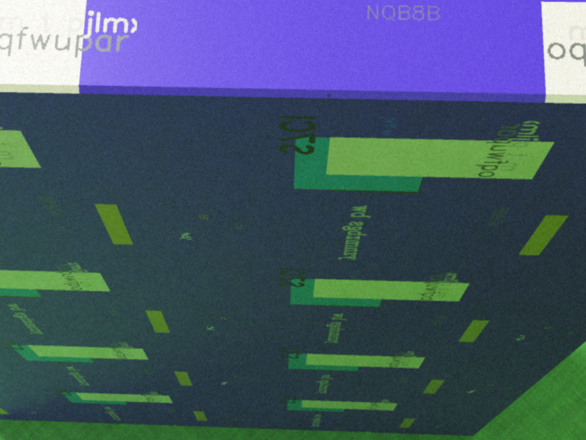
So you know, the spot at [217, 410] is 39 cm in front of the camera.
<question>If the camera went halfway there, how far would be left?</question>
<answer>19.5 cm</answer>
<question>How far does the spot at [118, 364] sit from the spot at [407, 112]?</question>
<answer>18.8 cm</answer>
